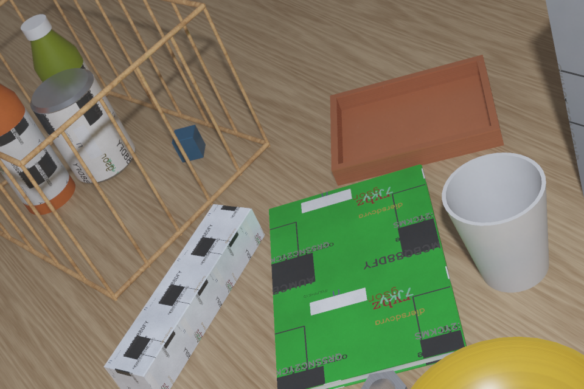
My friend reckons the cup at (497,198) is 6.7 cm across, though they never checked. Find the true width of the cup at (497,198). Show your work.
Distance from the camera: about 70.3 cm
Endpoints: (453, 224), (546, 220)
Span in the image = sqrt((546 - 453)^2 + (224 - 220)^2) = 93 px
Focal length: about 950 px
Physical span = distance from the camera * span in the image / focal length = 70.3 * 93 / 950 = 6.9 cm
